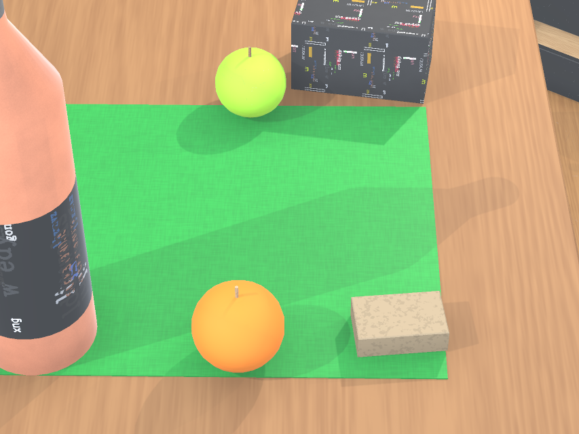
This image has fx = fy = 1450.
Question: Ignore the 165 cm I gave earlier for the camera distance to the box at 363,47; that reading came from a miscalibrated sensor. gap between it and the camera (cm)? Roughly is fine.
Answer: Approx. 126 cm.

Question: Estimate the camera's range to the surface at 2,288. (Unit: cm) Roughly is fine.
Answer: Approx. 100 cm.

